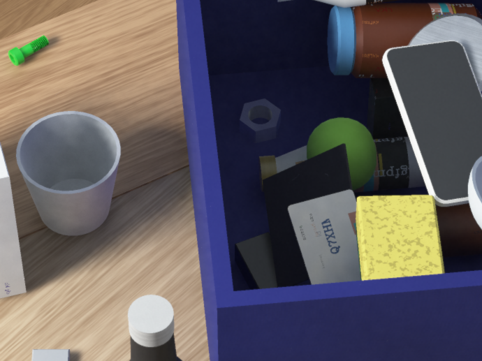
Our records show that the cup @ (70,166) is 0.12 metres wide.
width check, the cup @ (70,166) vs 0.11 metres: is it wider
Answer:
yes
